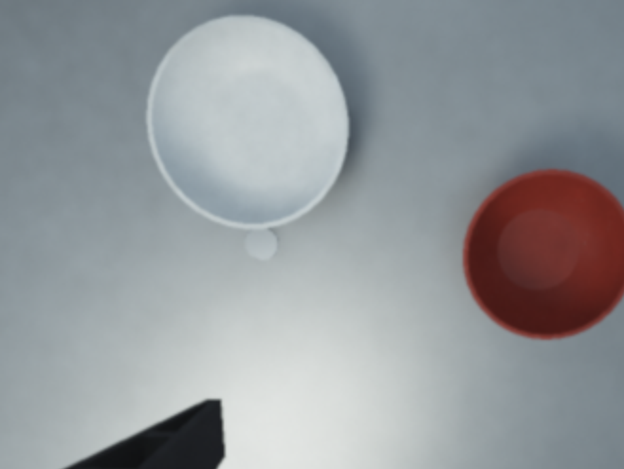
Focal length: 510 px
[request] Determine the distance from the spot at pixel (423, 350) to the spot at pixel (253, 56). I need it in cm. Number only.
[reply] 22.8
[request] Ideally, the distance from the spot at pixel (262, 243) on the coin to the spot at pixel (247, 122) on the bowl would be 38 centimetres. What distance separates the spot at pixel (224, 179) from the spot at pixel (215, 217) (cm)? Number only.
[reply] 3.3
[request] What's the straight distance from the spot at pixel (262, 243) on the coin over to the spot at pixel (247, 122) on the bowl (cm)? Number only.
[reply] 8.2
